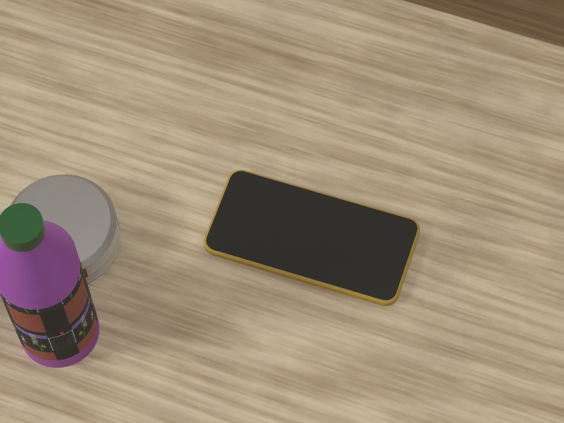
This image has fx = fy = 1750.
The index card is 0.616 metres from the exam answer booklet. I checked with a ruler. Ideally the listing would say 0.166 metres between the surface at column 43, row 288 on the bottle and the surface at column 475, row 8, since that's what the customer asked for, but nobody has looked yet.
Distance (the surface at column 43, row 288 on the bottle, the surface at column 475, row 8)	1.313 metres
